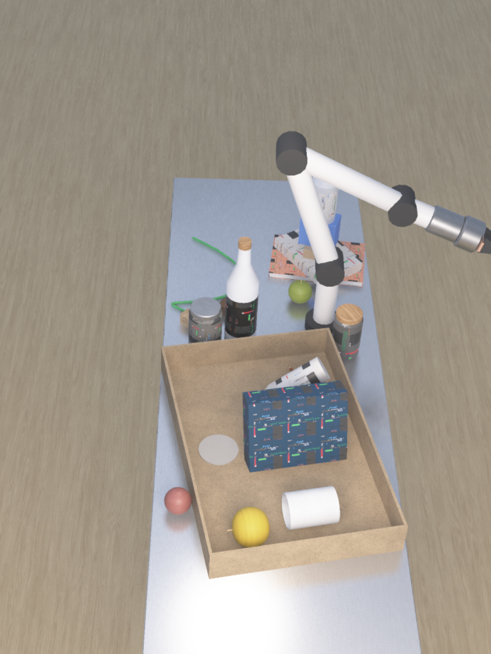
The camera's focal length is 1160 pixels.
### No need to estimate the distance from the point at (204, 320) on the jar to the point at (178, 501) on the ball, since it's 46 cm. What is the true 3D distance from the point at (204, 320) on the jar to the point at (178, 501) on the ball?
46 cm

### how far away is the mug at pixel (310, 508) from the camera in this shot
About 215 cm

